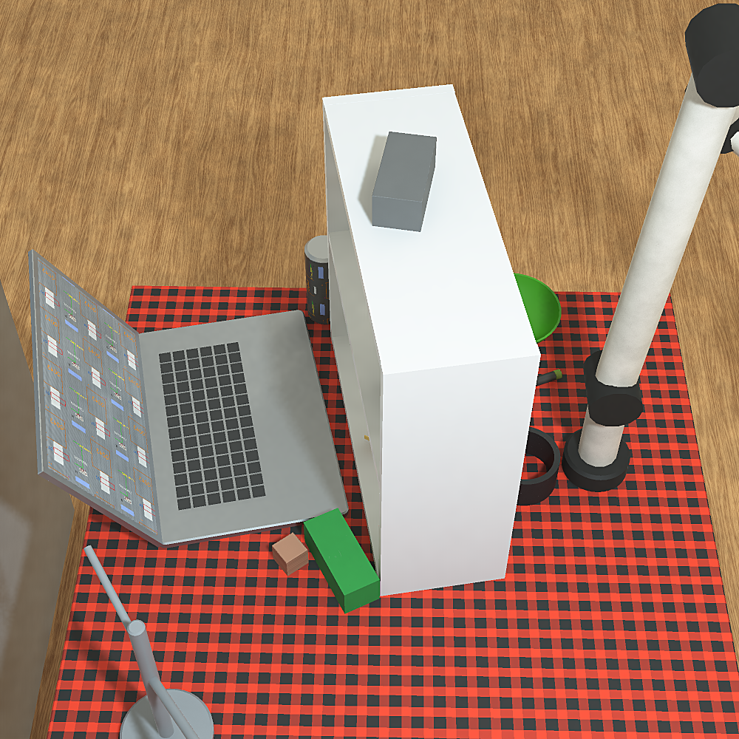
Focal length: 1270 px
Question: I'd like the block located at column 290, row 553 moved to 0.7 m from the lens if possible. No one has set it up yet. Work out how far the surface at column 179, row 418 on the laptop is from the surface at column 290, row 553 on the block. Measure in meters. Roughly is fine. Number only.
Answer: 0.3

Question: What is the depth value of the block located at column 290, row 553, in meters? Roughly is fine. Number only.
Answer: 1.5

